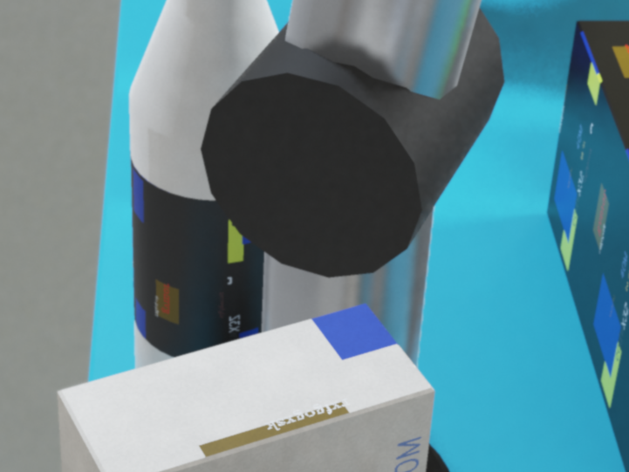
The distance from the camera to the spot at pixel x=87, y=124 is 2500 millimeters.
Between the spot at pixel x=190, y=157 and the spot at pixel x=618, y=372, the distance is 201 millimeters.
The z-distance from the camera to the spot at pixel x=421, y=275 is 546 millimeters.
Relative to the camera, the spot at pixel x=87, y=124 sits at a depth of 2500 millimeters.
